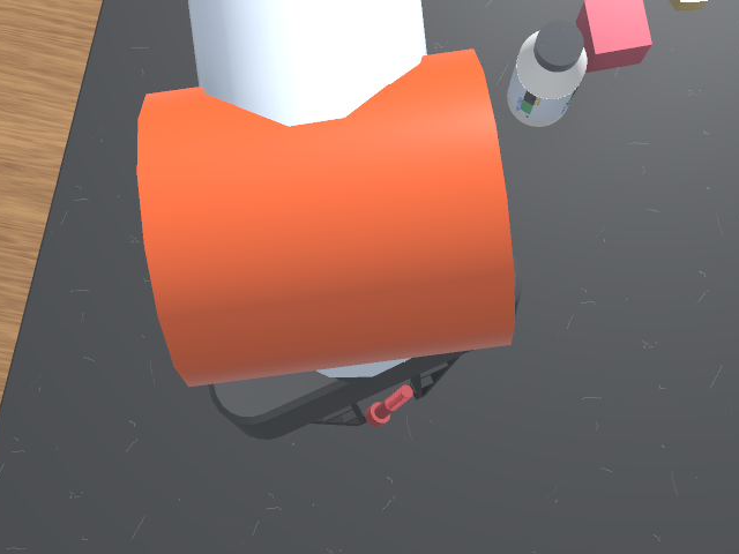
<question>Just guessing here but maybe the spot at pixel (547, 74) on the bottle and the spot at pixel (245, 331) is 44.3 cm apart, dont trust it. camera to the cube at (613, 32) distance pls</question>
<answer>Looks like 79 cm.</answer>
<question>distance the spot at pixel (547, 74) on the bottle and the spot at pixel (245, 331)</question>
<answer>Close to 48.5 cm.</answer>
